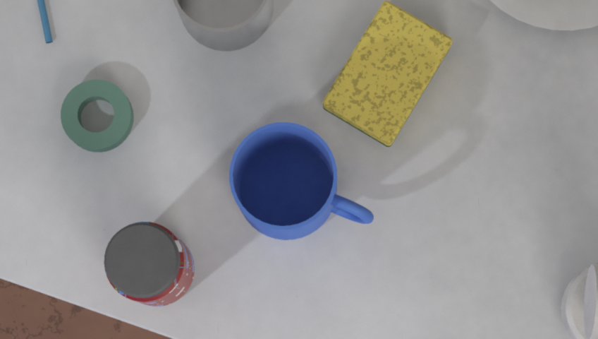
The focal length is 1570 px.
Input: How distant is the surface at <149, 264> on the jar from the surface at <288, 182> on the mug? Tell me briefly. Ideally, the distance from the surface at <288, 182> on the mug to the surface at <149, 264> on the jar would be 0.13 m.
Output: Around 0.18 m.
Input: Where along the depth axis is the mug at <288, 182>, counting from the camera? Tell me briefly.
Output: 1.37 m, roughly.
